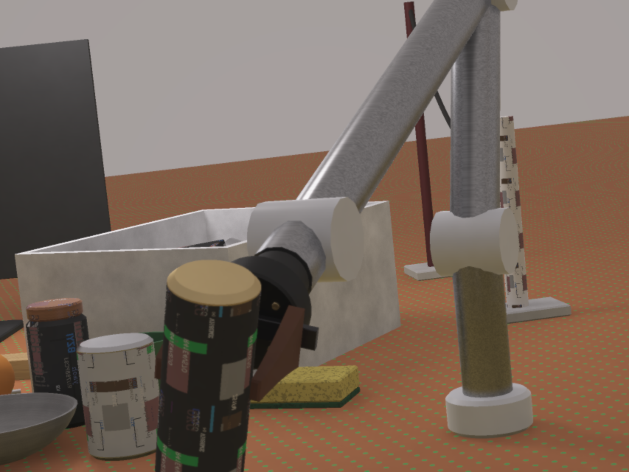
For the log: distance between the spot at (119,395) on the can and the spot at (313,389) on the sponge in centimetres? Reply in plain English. About 22.7 cm apart.
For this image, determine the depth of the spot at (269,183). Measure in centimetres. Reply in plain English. Somewhere near 467.9 cm.
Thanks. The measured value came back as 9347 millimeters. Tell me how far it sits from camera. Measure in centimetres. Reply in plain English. That's given as 934.7 cm.
